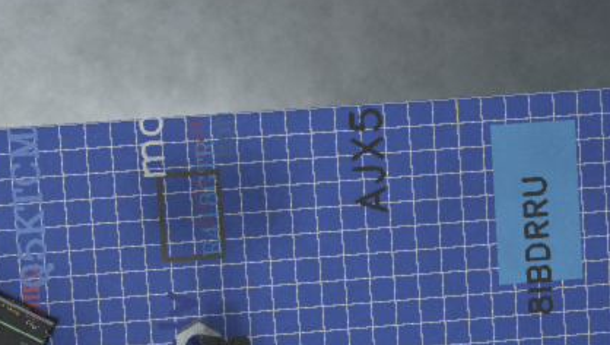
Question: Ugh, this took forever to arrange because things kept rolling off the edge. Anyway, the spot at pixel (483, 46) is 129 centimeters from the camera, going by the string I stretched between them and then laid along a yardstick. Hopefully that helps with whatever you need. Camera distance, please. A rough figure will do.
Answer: 129 centimeters

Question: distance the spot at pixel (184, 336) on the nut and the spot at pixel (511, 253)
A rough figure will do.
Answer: approx. 18 centimeters

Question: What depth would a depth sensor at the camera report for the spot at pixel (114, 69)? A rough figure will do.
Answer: approx. 110 centimeters

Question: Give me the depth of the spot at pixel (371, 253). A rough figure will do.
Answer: approx. 28 centimeters

